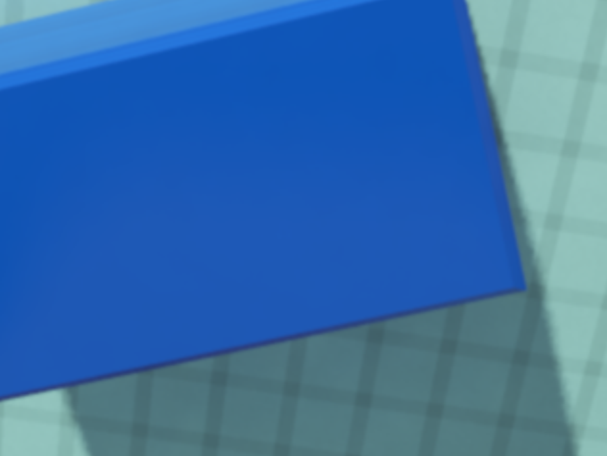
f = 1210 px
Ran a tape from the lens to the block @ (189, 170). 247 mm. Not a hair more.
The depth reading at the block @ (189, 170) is 247 mm.
